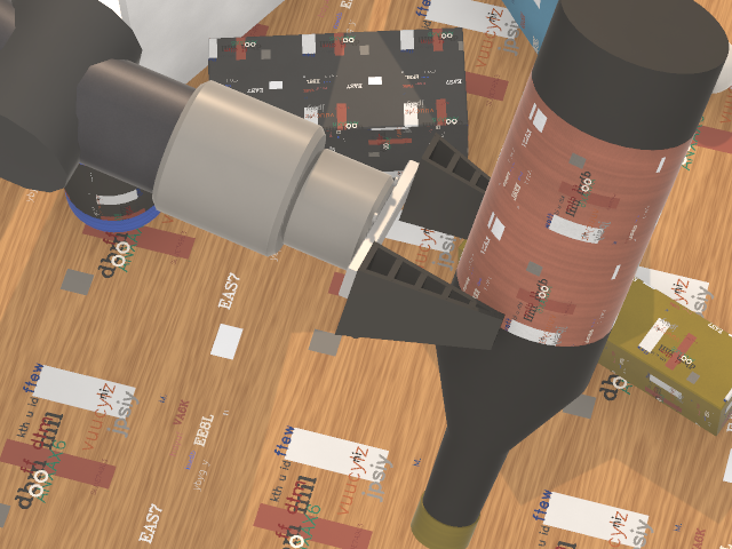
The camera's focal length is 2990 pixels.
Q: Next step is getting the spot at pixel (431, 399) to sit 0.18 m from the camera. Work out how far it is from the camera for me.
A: 1.73 m
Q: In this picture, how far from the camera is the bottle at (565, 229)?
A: 1.3 m
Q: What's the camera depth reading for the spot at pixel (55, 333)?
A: 1.75 m
